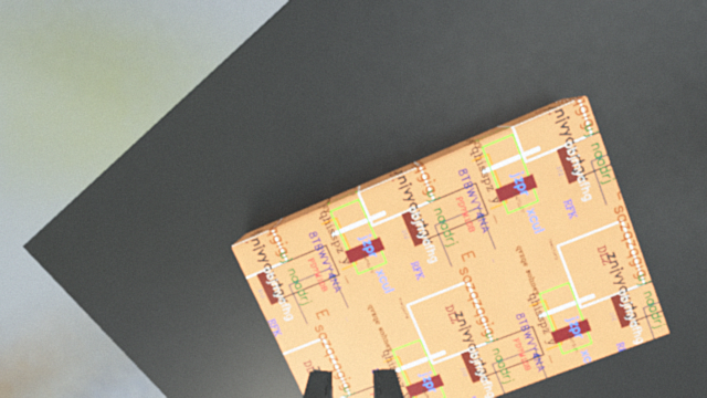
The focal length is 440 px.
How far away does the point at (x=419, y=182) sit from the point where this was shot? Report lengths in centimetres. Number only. 25.1
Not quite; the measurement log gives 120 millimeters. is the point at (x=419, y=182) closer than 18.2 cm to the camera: yes
